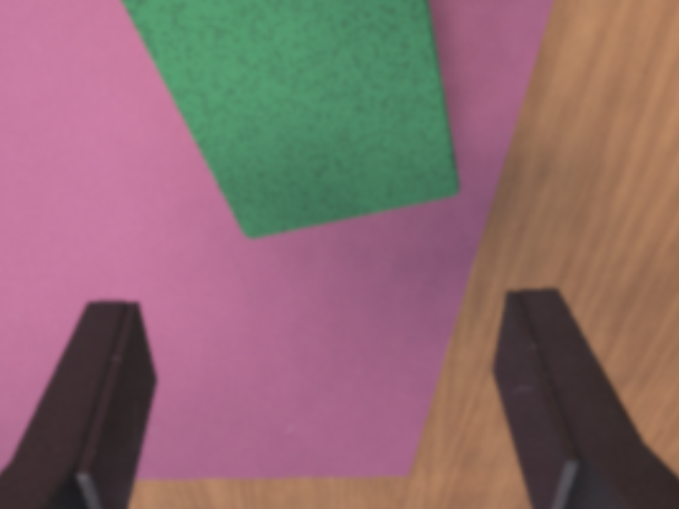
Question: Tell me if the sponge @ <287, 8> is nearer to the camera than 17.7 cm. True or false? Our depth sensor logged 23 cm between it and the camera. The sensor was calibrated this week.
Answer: False.

